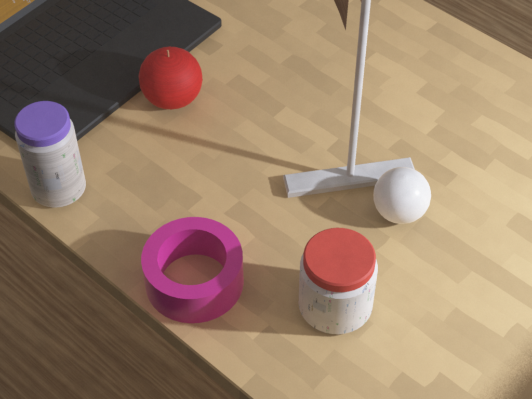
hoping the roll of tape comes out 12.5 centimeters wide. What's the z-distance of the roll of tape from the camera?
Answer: approx. 117.1 centimeters
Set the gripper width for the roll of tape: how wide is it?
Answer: approx. 10.8 centimeters
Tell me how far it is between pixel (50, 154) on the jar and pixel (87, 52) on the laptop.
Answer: approx. 27.8 centimeters
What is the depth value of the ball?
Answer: approx. 116.7 centimeters
